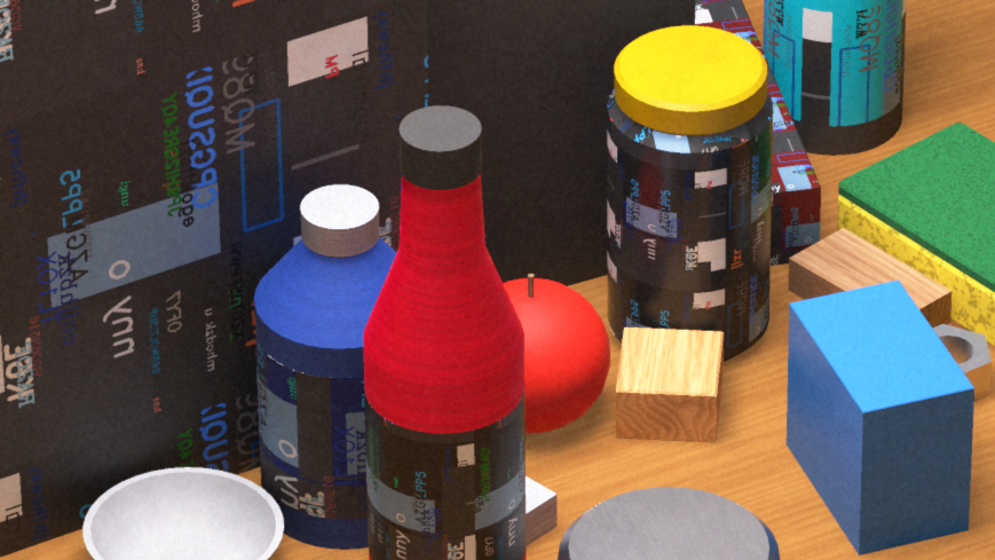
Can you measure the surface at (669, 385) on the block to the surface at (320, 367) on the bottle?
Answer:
0.17 m.
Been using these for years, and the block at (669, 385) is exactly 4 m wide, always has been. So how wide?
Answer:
That 4 m doesn't fit this picture. I'd estimate 0.04 m.
